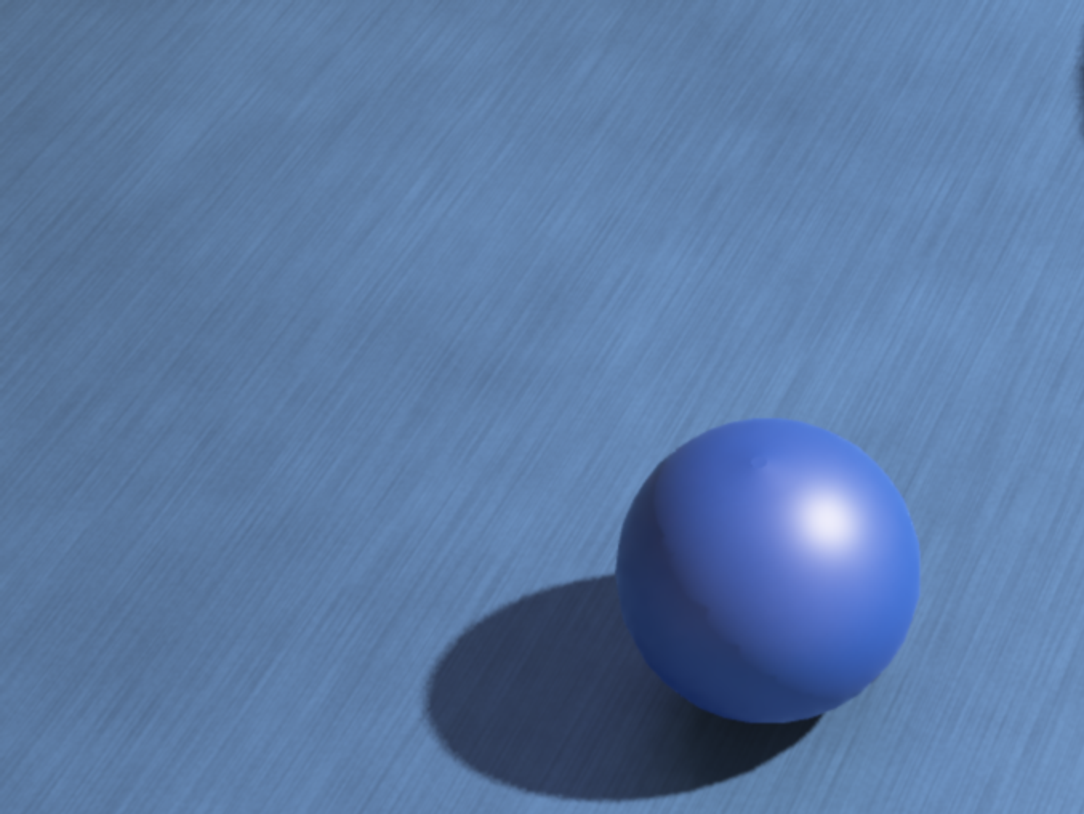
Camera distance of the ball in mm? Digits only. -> 311
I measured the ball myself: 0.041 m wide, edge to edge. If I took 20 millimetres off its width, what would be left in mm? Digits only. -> 21
